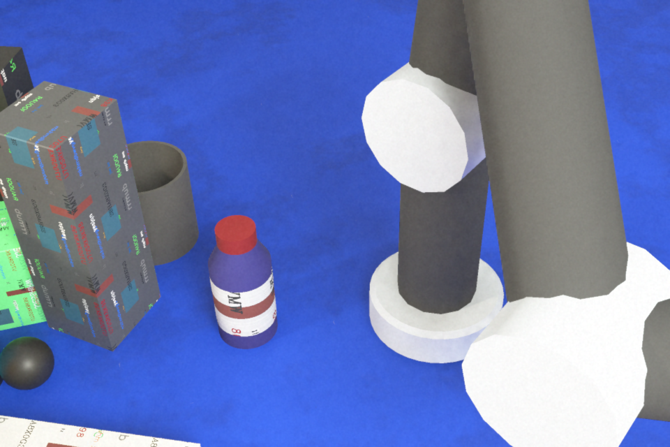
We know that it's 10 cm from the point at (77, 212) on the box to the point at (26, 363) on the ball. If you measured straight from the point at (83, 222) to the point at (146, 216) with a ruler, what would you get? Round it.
10 cm
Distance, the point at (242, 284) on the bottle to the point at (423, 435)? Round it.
14 cm
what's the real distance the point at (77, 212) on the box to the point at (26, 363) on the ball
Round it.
10 cm
